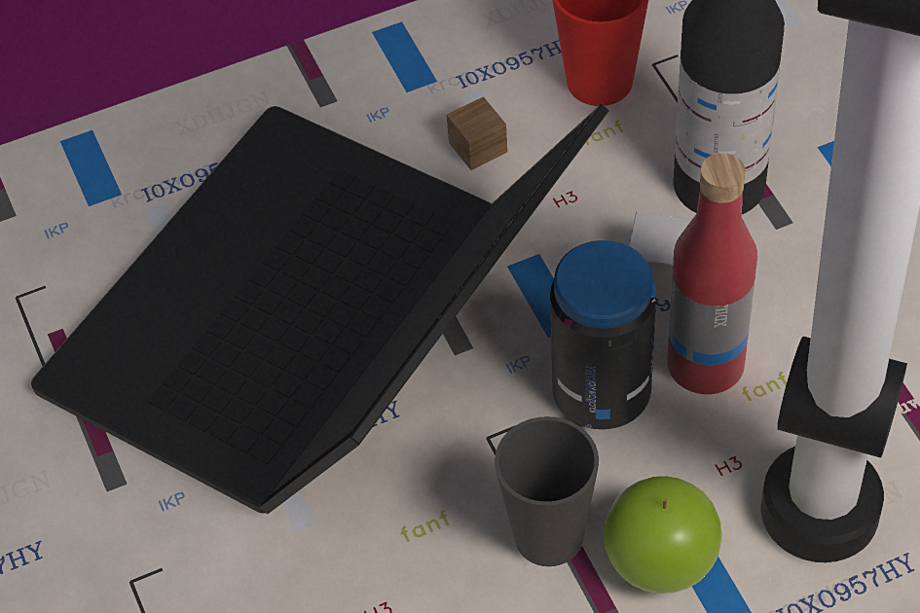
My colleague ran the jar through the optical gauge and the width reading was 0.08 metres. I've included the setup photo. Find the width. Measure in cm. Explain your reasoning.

Physical span ≈ 8.0 cm (from the question)
There's nothing to calculate: the width is 8.0 cm.
